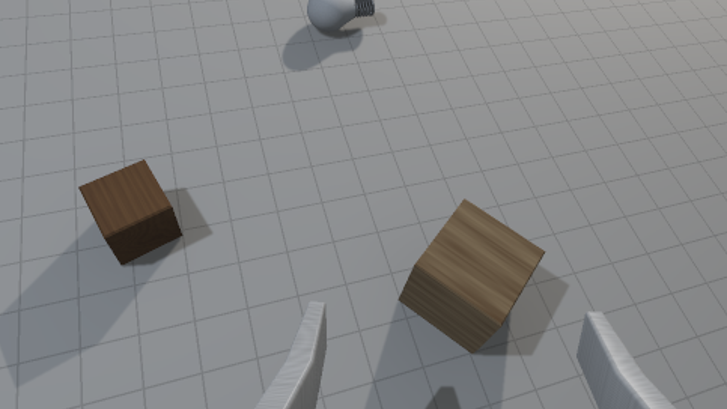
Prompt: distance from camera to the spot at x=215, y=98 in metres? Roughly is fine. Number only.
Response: 0.28

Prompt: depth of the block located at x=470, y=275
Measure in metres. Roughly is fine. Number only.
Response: 0.2

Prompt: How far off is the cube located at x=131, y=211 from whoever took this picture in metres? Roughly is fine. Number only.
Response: 0.22

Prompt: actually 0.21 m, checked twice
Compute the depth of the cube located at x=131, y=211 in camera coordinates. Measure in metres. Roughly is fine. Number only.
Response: 0.21

